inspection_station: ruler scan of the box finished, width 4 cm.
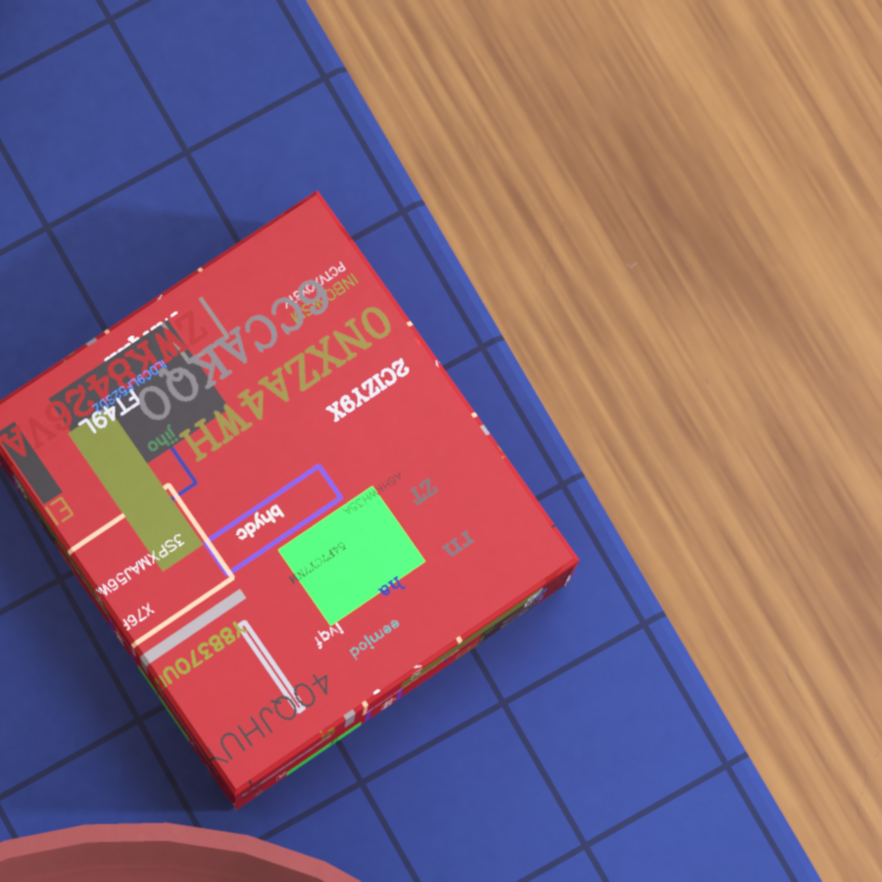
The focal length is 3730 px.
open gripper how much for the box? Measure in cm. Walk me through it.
True size = 4.0 cm (given)
Answer: 4.0 cm
